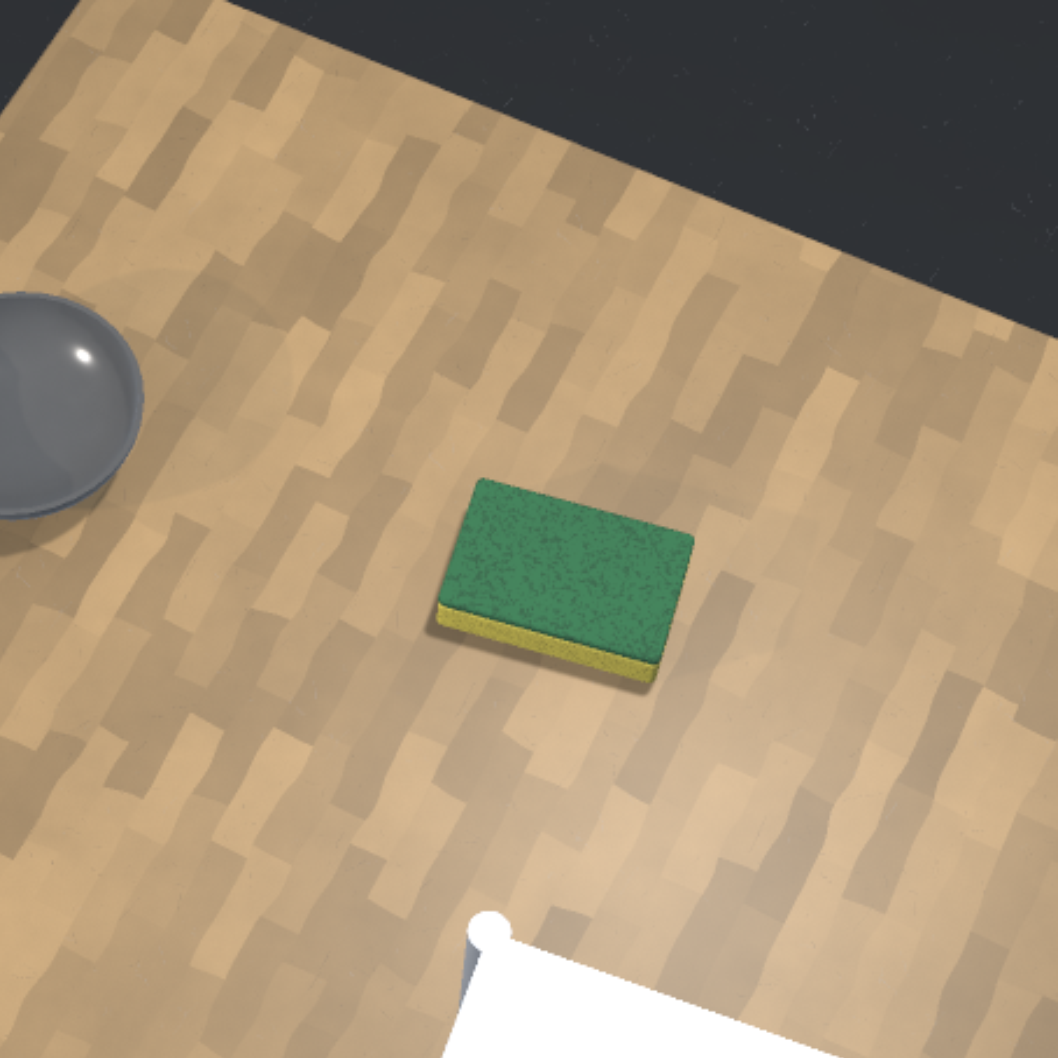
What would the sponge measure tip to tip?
Roughly 0.11 metres
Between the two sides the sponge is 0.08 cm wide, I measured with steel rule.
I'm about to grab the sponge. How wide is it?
That 0.08 cm doesn't fit this picture. I'd estimate 0.08 metres.
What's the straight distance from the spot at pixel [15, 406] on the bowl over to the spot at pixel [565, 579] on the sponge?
Roughly 0.3 metres
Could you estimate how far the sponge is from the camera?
Roughly 1.32 metres
